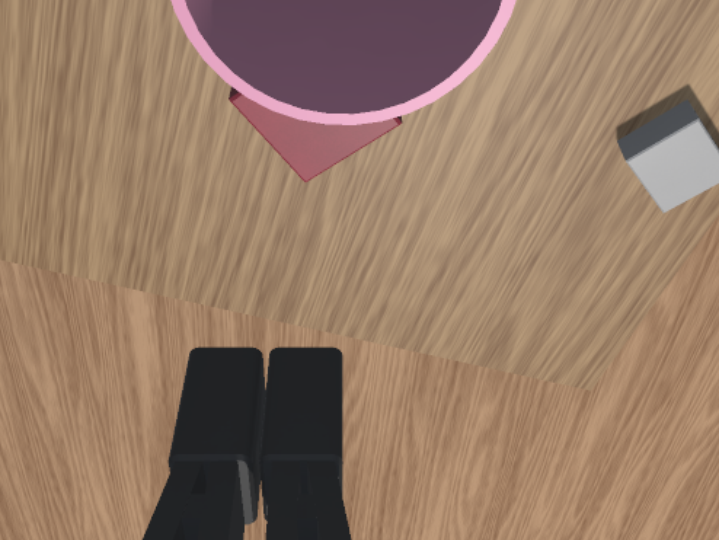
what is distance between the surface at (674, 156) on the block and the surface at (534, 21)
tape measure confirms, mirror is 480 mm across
74 mm
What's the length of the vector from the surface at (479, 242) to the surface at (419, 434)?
130 mm
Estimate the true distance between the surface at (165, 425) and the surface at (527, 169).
231 mm
